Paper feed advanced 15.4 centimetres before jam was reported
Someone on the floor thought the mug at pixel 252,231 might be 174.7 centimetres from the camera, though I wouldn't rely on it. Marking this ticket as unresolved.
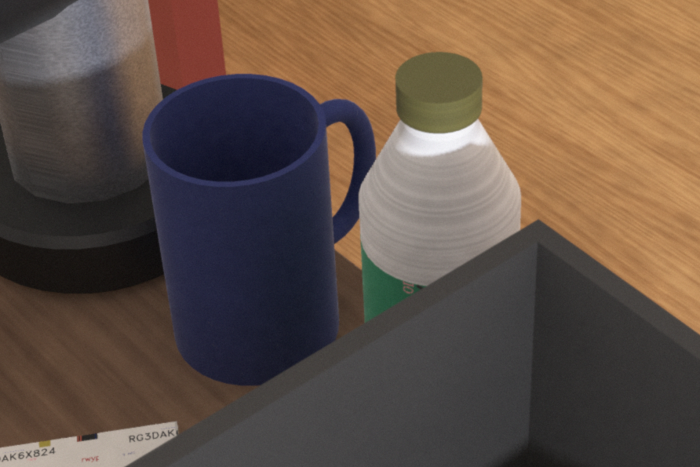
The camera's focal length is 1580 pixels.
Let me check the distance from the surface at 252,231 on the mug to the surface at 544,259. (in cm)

16.5 centimetres.

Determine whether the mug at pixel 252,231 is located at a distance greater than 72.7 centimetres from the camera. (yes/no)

No.

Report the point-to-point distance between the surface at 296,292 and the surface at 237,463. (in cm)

21 centimetres.

